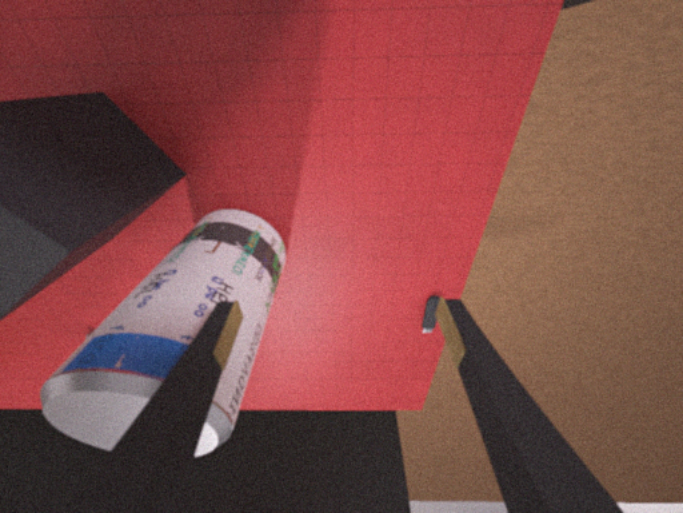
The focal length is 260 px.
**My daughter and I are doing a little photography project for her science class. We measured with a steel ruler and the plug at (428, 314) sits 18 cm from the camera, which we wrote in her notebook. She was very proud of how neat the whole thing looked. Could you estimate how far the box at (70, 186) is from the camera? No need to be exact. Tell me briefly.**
8 cm.

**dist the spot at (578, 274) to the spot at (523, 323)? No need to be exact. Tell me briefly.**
I get 28 cm.

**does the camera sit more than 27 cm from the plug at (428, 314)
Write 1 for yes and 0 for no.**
0

